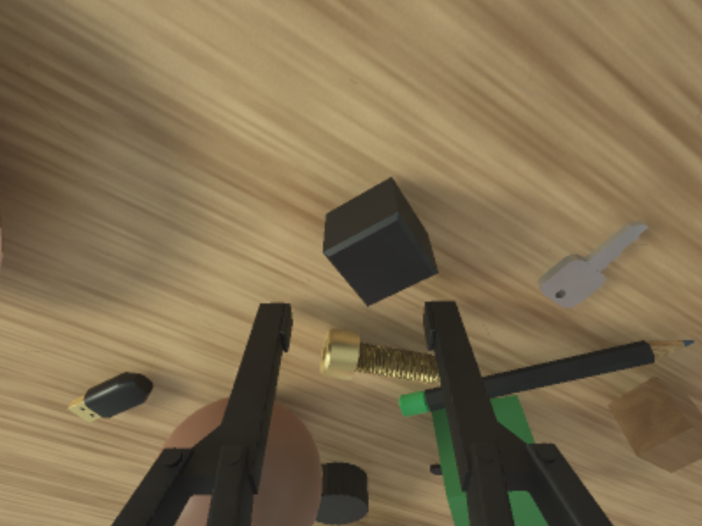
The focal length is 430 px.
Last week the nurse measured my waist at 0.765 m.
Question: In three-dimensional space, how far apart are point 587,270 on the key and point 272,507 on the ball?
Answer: 0.137 m.

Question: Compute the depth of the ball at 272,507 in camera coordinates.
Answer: 0.15 m.

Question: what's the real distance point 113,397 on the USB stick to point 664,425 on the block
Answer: 0.231 m.

